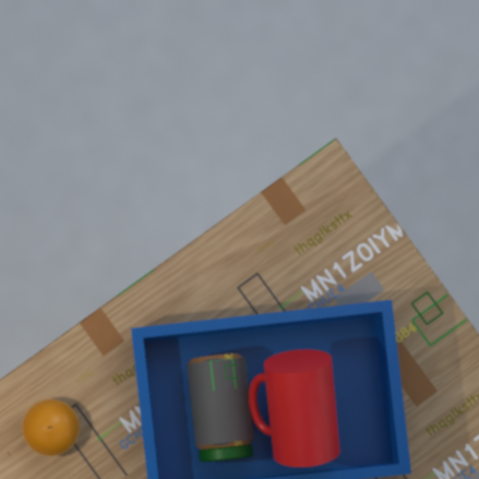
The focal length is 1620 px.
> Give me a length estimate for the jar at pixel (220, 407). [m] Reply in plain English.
Along its longest axis, the jar at pixel (220, 407) measures 0.12 m.
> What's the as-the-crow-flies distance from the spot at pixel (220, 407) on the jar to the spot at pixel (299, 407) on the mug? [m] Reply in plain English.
In the real scene, the spot at pixel (220, 407) on the jar and the spot at pixel (299, 407) on the mug are separated by 0.11 m, point to point.
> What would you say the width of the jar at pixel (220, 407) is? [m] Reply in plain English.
The physical width of the jar at pixel (220, 407) comes out to 0.06 m.
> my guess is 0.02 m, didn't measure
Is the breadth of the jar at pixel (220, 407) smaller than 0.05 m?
nope
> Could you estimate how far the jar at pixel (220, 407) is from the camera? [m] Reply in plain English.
Along the camera's viewing axis, the jar at pixel (220, 407) is 1.85 m out.
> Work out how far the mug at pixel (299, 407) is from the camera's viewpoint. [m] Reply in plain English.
The mug at pixel (299, 407) is at a depth of 1.78 m.
